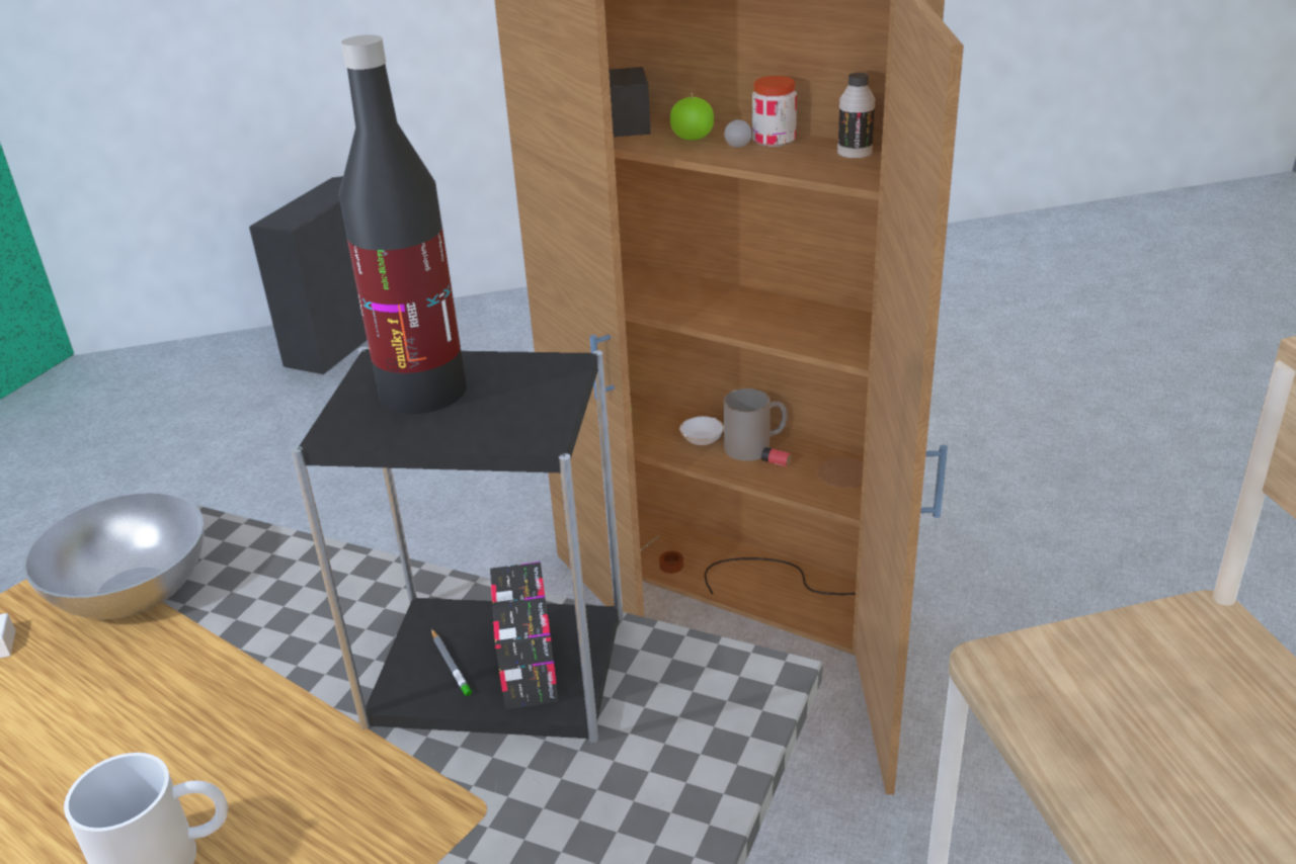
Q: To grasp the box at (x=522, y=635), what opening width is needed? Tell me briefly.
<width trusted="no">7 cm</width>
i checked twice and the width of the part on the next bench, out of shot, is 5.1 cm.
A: Somewhere near 5 cm.
